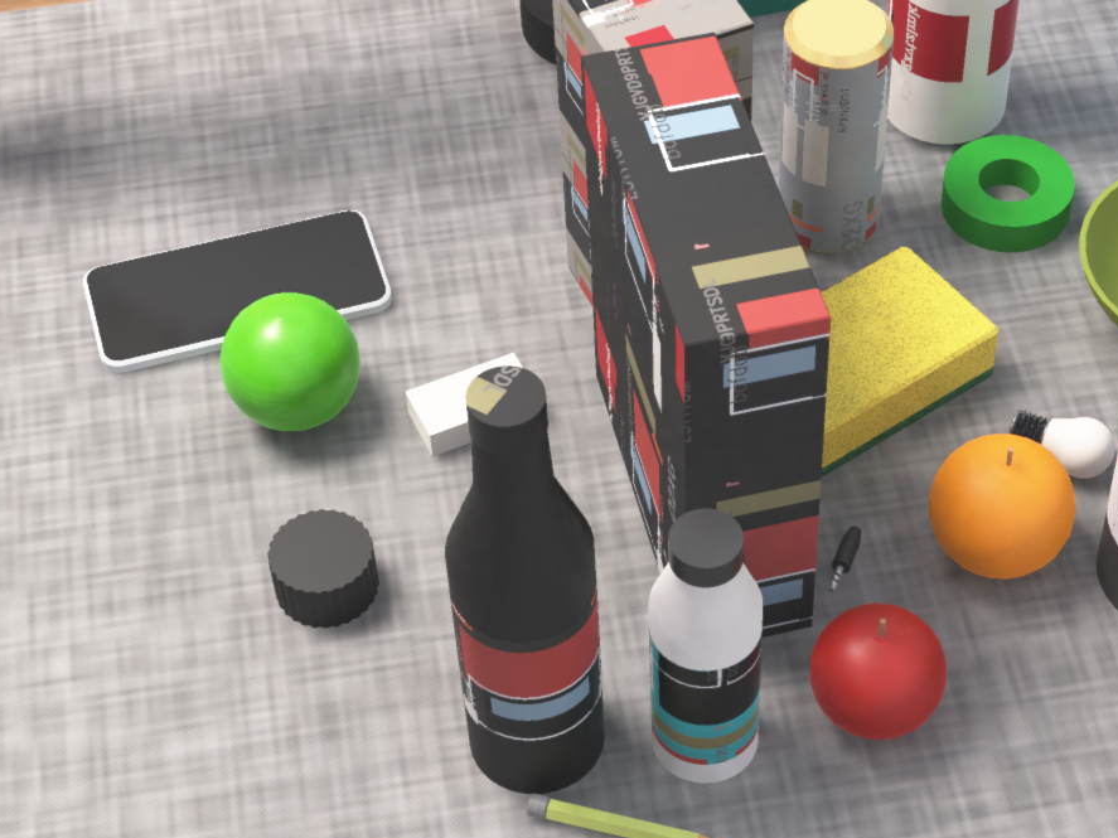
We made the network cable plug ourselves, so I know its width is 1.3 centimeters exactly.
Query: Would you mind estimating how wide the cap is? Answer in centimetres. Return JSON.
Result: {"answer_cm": 4.6}
